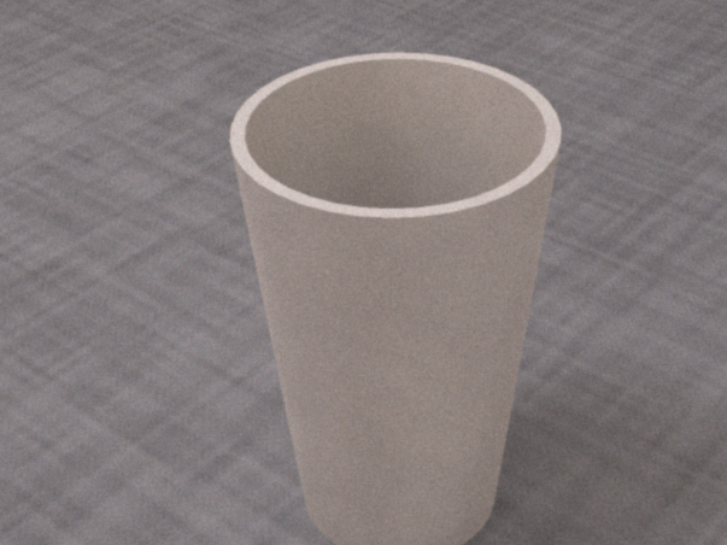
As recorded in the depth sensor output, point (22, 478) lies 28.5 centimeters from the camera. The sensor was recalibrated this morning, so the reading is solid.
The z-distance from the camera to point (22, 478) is 28.5 centimeters.
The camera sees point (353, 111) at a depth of 25.5 centimeters.
